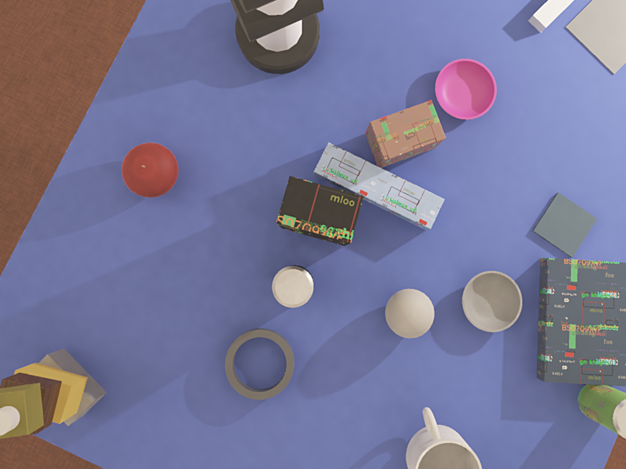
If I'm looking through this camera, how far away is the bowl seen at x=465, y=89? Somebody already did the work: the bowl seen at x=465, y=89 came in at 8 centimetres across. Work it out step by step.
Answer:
Real span = 8.0 cm (as stated)
Edges: (435, 88), (496, 88)
Apparent span = 496 − 435 = 61 px
Focal length ≈ 740 px
Depth = focal length × real span / apparent span = 740 × 8.0 / 61 = 97.0 cm
